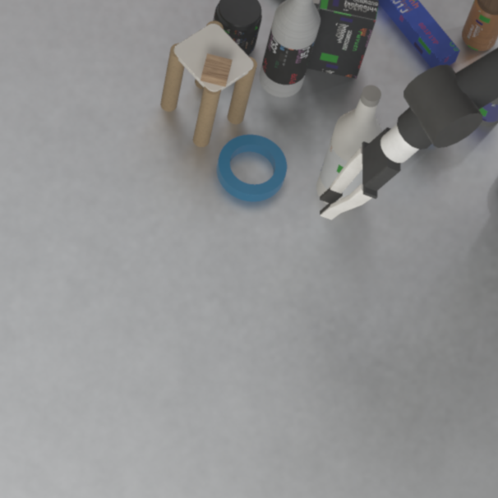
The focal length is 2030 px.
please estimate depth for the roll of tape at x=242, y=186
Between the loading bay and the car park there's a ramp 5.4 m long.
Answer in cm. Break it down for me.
True size ≈ 11.2 cm
Endpoints: (218, 159), (284, 176)
Size in pixels = sqrt((284 - 218)^2 + (176 - 159)^2) = 68 px
Depth = focal length * true size / size in pixels = 2030 * 11.2 / 68 = 334.4 cm
